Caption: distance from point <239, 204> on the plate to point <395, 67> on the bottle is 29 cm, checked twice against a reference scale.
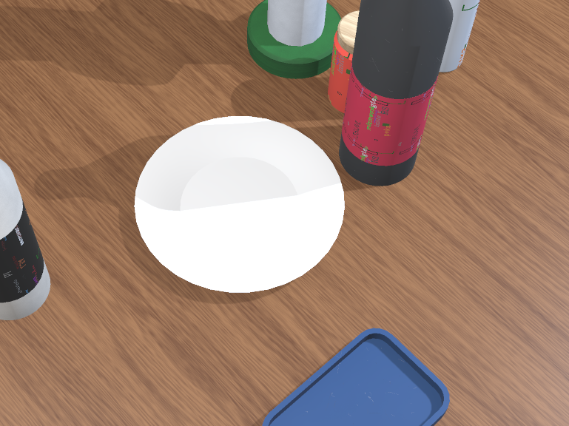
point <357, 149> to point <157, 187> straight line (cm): 26
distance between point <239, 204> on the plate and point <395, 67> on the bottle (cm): 29
